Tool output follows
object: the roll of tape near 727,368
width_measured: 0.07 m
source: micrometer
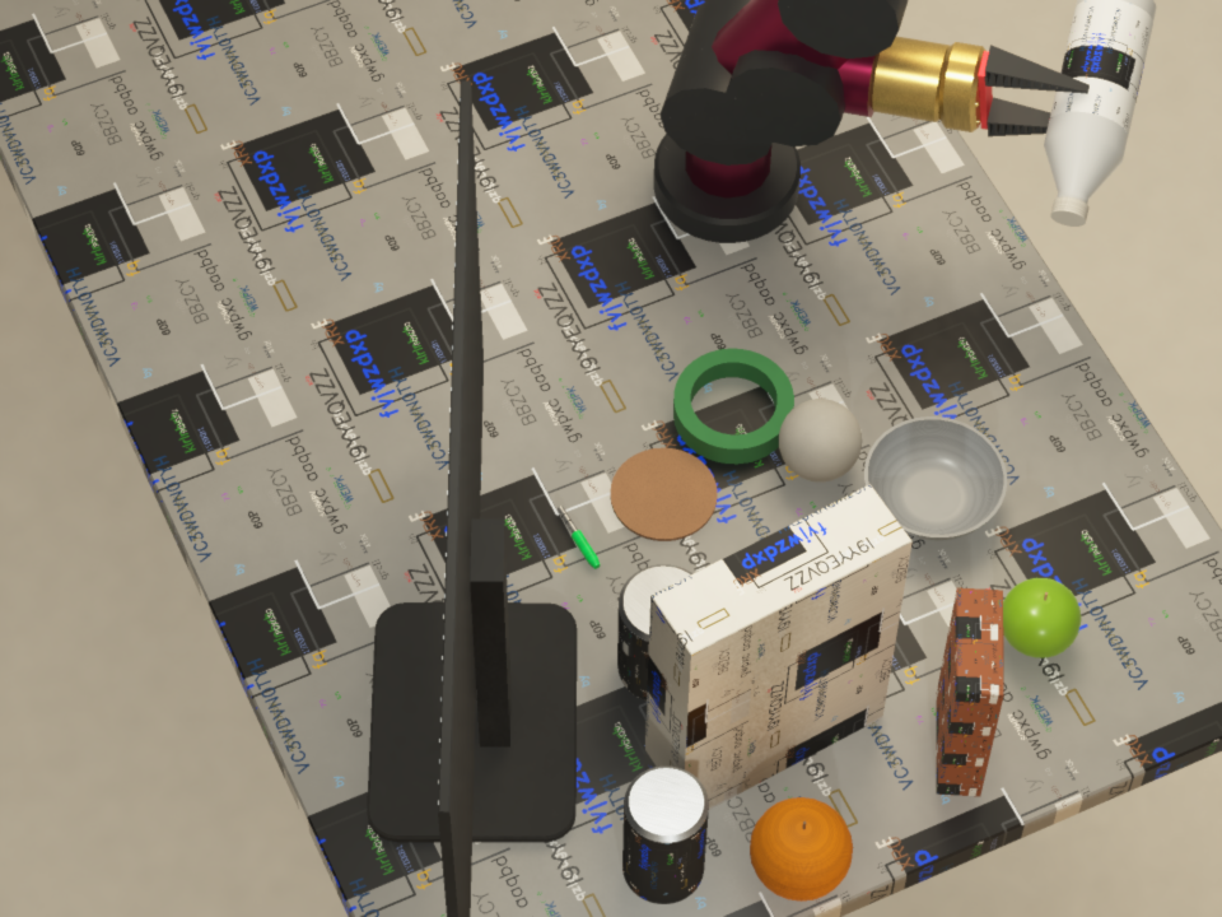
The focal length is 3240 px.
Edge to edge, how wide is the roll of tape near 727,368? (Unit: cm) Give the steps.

Real size = 7.0 cm (from the question)
No estimate is needed, so the answer is 7.0 cm.
